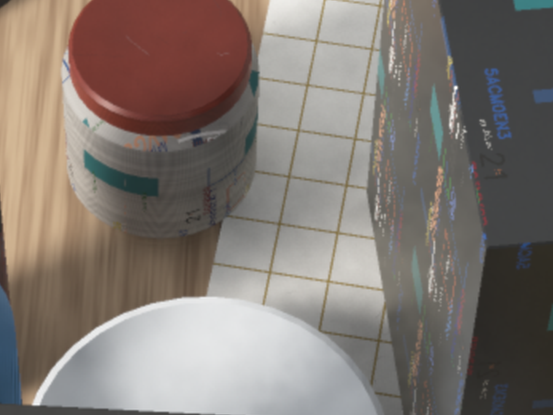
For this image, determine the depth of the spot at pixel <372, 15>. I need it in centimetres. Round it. 140
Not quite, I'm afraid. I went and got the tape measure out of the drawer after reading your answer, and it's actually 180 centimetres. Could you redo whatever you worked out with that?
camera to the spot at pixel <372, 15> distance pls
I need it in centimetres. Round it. 180
